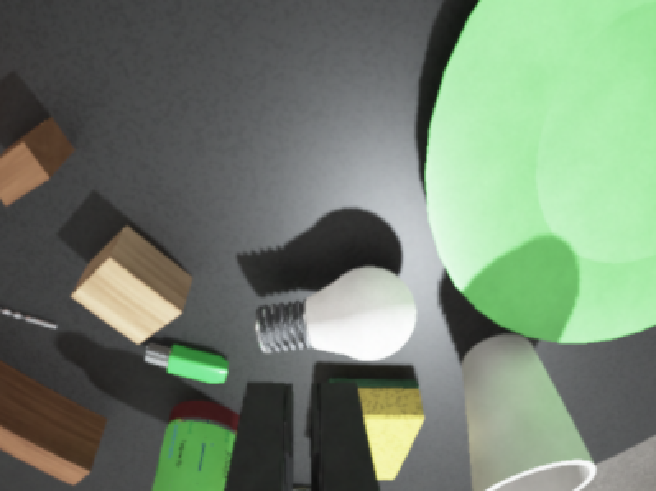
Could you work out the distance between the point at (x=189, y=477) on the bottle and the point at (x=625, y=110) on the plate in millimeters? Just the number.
321
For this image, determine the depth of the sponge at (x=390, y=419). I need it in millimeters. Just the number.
286
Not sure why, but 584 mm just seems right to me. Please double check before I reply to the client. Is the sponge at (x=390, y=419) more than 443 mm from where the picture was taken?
no
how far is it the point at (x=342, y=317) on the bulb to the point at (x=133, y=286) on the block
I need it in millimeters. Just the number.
101
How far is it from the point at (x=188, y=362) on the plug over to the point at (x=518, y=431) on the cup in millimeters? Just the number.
193
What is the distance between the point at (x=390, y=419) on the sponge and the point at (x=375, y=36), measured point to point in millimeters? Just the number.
220
